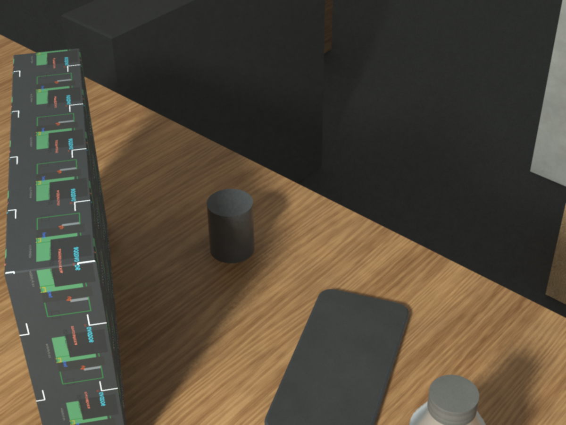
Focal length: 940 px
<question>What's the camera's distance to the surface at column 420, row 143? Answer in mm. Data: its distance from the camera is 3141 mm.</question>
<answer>3141 mm</answer>
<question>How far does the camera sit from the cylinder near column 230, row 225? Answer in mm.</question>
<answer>approx. 956 mm</answer>
